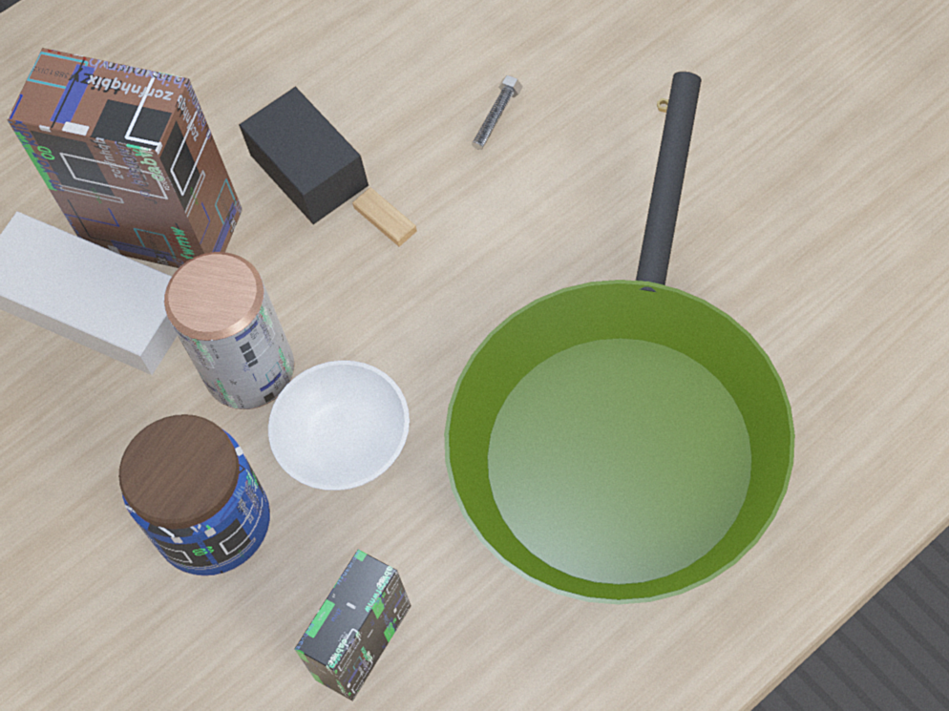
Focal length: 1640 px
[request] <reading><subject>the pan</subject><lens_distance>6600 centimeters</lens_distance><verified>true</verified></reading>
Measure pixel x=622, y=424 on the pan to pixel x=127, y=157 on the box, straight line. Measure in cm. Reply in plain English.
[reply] Approximately 38 centimeters.
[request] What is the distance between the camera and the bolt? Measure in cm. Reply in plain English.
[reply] 128 centimeters, roughly.
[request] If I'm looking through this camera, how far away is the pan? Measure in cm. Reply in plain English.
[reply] Roughly 117 centimeters. The 6600 centimeters figure must have the wrong number or unit.
